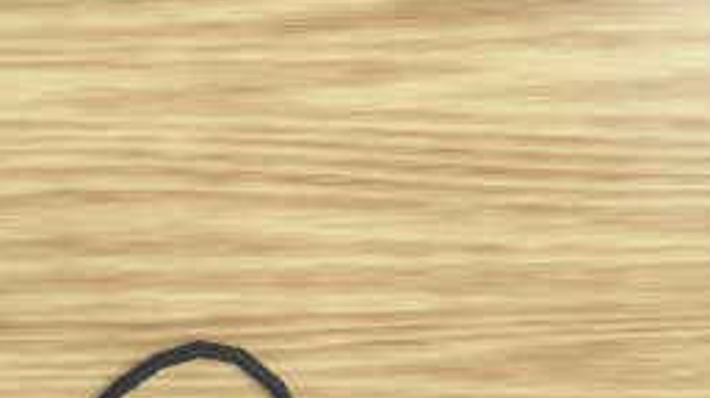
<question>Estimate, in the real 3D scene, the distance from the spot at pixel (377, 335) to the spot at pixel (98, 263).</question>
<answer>The 3D distance between the spot at pixel (377, 335) and the spot at pixel (98, 263) comes to 10cm.</answer>
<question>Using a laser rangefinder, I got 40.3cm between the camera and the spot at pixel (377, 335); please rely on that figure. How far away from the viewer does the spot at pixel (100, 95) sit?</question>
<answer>The spot at pixel (100, 95) is at a depth of 39cm.</answer>
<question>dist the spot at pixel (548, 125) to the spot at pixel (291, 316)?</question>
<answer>The direct distance between the spot at pixel (548, 125) and the spot at pixel (291, 316) works out to 10.9cm.</answer>
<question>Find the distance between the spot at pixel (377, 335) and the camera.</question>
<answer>The range from the camera to the spot at pixel (377, 335) is 40.3cm.</answer>
